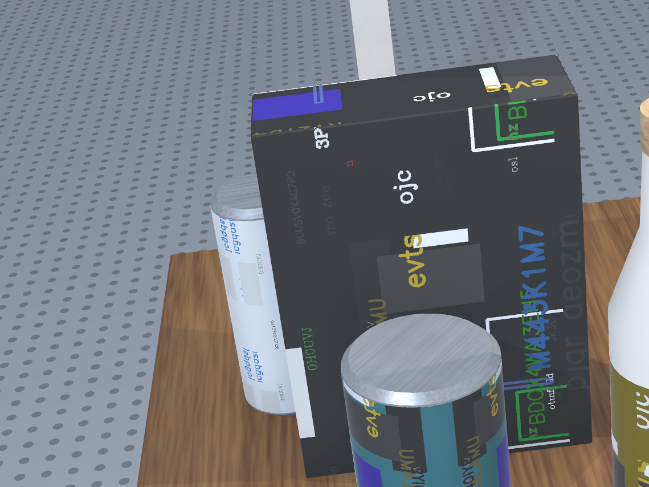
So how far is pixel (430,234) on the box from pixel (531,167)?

About 2.3 inches.

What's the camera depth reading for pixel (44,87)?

About 135.4 inches.

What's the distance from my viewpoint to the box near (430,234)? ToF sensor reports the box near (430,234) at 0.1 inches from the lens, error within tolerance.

0.1 inches can't be right. It looks like about 26.6 inches.

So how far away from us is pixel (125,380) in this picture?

Approximately 87.1 inches.

